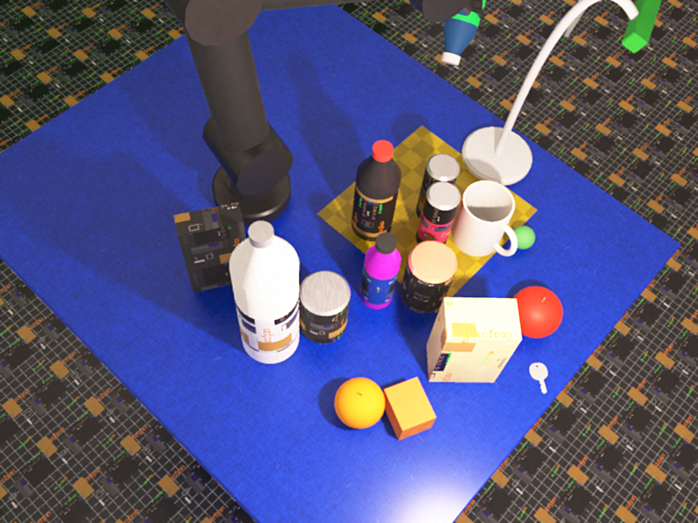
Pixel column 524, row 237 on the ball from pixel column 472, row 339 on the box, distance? roughly 0.302 m
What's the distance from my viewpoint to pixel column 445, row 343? roughly 0.991 m
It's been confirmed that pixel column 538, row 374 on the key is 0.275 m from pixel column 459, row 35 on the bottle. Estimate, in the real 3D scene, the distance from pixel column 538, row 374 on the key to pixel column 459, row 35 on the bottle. 0.275 m
